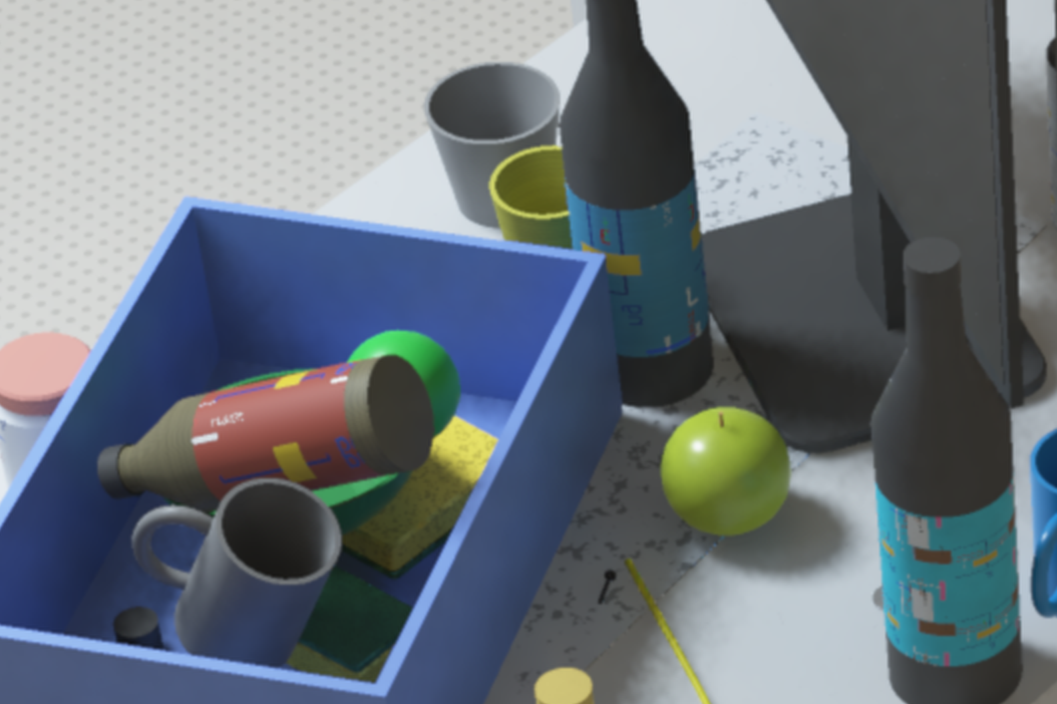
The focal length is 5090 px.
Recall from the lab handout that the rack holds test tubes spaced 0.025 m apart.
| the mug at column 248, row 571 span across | 0.1 m. |
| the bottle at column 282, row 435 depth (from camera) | 2.8 m. |
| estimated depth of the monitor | 2.8 m. |
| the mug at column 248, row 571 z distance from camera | 2.7 m. |
